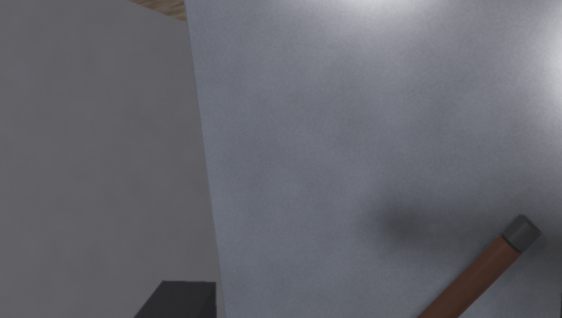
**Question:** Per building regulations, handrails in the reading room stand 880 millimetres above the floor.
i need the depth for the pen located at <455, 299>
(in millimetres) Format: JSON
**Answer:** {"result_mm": 184}

